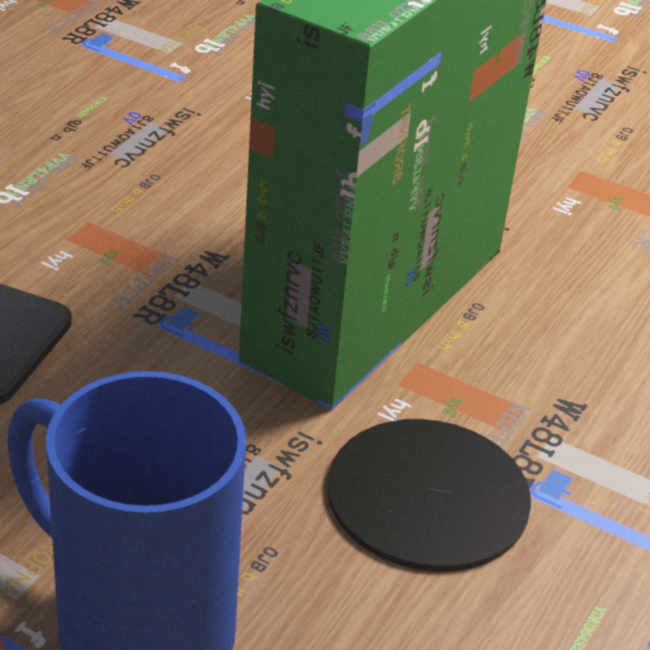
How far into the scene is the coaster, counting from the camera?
approx. 664 millimeters

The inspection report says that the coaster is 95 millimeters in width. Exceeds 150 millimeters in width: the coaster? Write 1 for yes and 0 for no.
0

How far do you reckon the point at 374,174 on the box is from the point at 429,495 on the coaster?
approx. 155 millimeters

